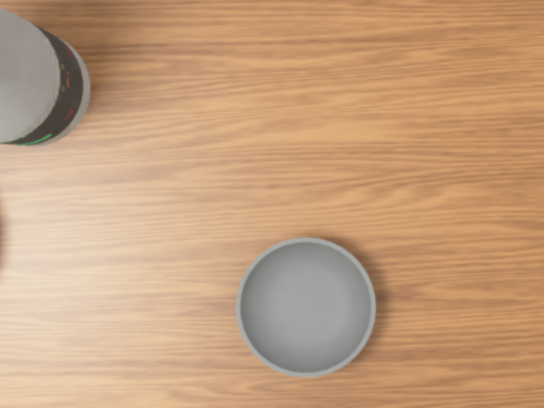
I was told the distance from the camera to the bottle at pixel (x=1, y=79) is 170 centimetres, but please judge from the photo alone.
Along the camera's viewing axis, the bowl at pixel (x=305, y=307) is 122 centimetres out.
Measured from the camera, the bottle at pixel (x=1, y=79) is 99 centimetres away.
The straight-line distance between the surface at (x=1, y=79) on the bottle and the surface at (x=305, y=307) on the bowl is 31 centimetres.
